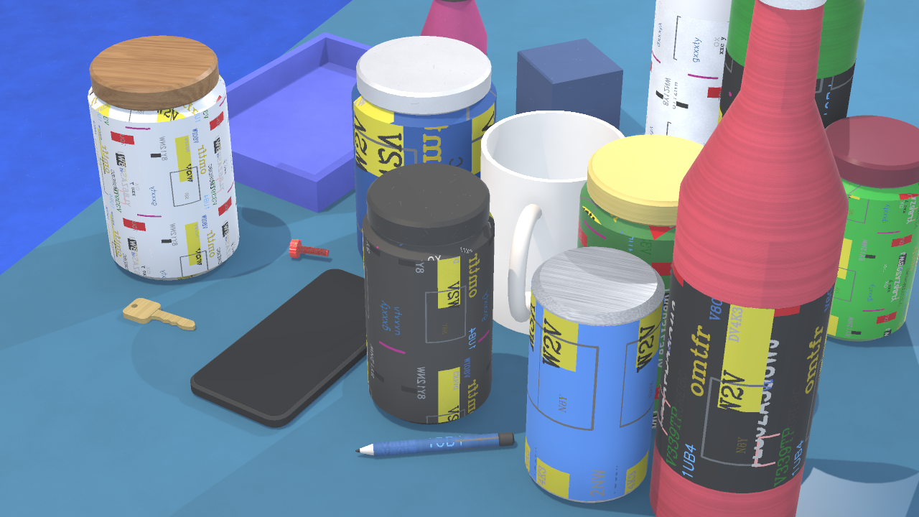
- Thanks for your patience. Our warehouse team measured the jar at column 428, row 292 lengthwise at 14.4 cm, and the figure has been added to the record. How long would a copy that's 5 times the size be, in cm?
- 72 cm
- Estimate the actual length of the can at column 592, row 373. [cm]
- 13.3 cm
